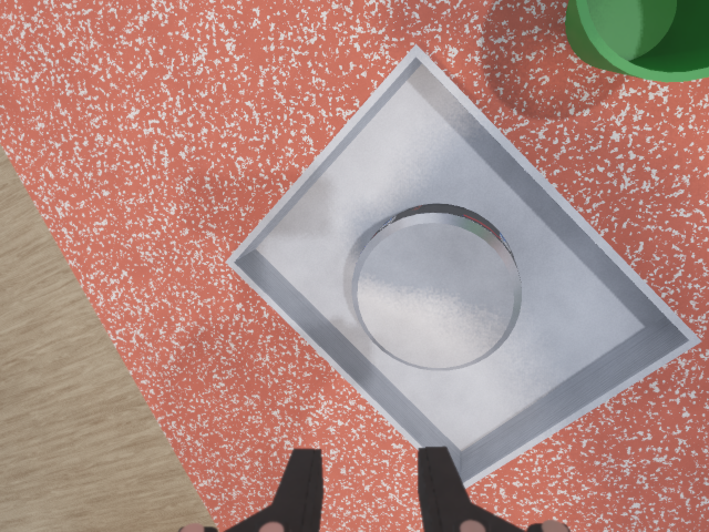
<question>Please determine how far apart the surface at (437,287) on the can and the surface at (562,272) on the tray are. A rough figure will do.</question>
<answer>3 inches</answer>
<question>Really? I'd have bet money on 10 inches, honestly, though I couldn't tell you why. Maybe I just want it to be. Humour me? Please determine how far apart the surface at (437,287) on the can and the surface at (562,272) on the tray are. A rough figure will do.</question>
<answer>3 inches</answer>
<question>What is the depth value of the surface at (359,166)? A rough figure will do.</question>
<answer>10 inches</answer>
